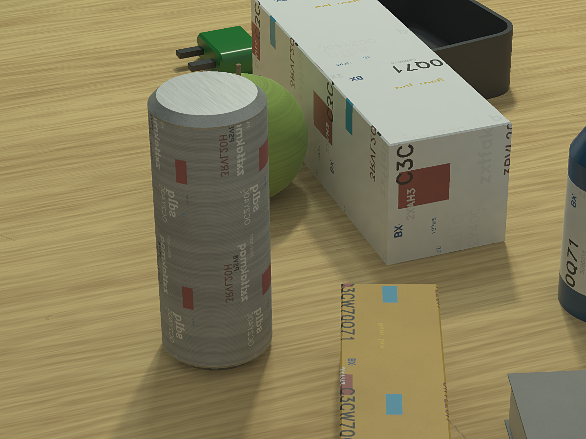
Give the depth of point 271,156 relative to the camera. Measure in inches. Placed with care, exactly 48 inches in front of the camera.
48 inches
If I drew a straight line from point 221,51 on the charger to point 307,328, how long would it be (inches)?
about 16.2 inches
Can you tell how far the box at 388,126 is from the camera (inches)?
about 45.8 inches
